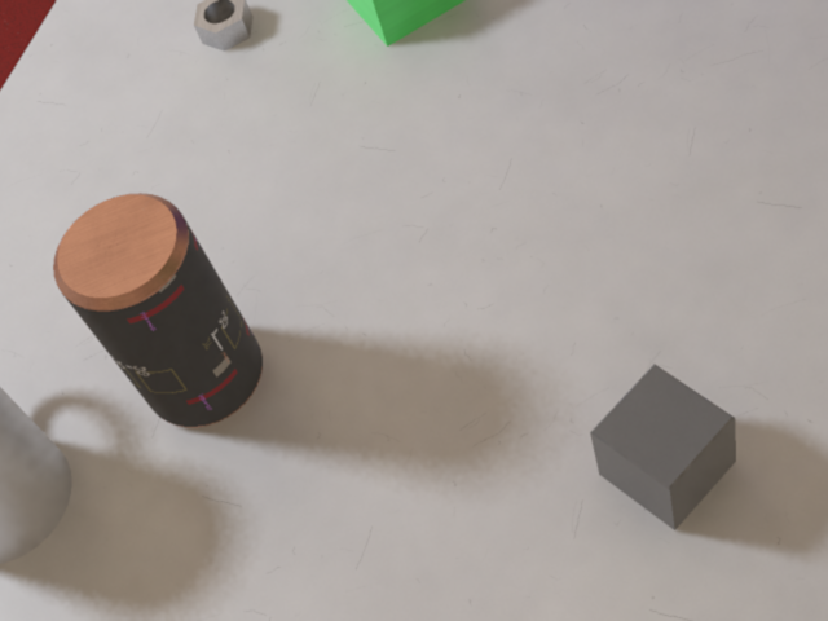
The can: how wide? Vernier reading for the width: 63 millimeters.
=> 63 millimeters.
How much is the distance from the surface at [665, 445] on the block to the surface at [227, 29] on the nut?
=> 409 millimeters.
